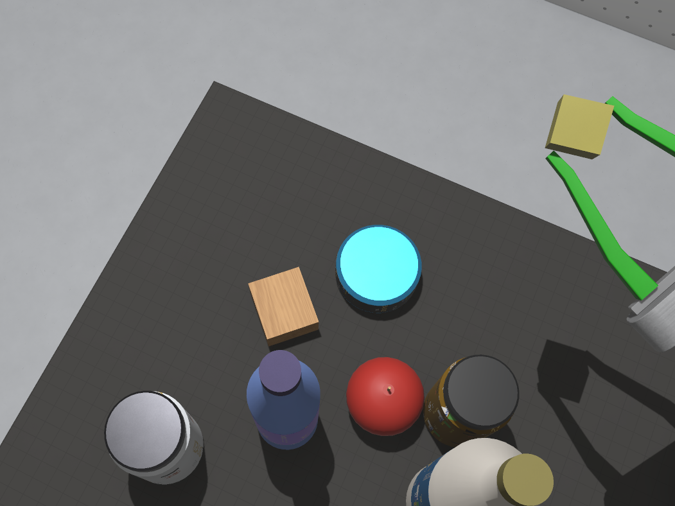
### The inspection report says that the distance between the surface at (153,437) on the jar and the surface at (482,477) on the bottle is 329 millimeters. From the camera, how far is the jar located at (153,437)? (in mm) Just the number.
805

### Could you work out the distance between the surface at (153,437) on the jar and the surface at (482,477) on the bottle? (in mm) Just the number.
329

